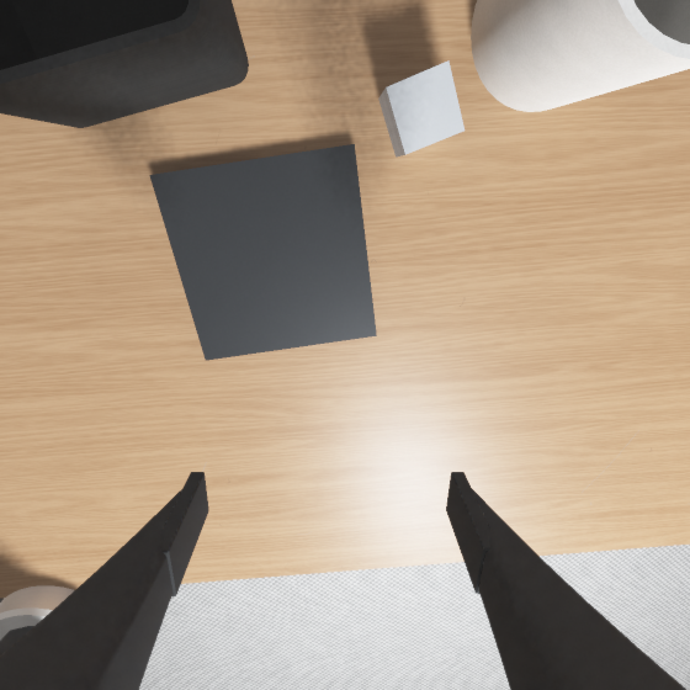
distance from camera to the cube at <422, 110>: 0.17 metres
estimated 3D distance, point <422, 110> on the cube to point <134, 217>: 0.15 metres
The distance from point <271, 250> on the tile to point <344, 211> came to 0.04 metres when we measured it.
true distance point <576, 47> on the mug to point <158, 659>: 1.91 metres
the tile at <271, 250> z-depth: 0.2 metres
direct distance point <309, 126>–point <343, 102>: 0.02 metres
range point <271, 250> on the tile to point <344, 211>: 0.04 metres
